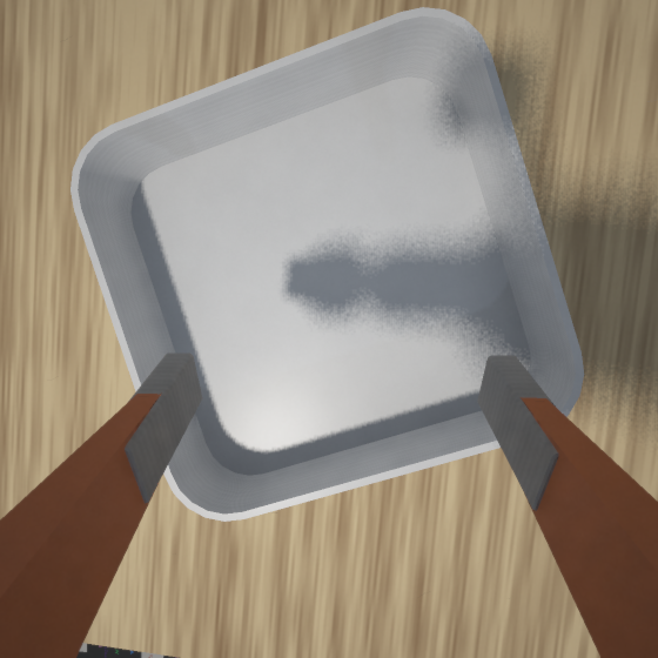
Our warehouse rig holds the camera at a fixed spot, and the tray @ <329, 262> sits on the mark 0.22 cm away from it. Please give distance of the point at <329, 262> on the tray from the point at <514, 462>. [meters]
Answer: 0.147m
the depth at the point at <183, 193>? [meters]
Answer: 0.219m
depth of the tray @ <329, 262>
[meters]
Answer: Roughly 0.216m. The 0.22 cm figure must have the wrong number or unit.
